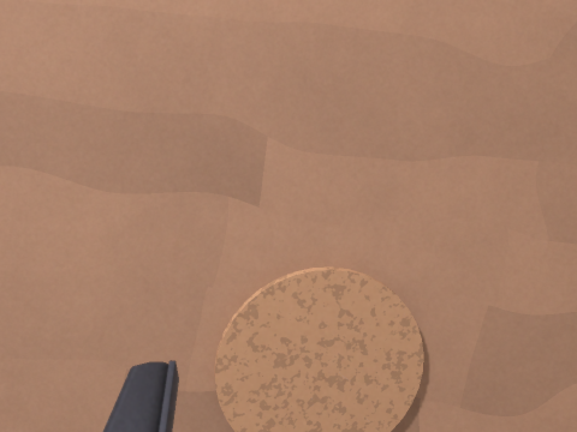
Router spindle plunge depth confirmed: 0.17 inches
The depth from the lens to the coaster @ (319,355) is 11.6 inches.
